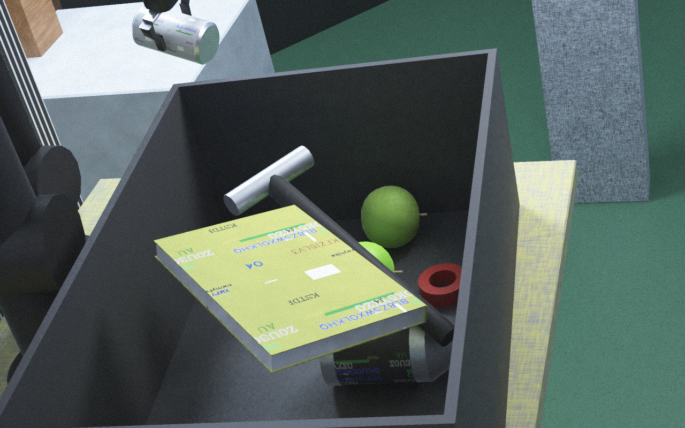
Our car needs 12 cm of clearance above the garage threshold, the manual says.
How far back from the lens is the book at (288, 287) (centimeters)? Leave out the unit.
112.8

